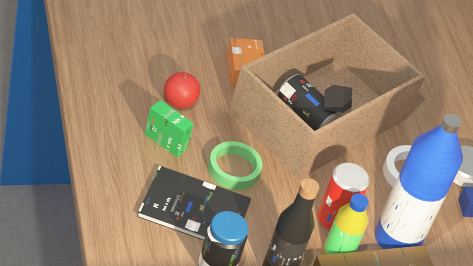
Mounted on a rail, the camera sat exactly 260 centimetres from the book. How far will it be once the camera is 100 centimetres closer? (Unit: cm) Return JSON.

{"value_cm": 160}

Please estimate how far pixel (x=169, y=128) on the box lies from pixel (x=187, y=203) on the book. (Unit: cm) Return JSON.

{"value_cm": 17}

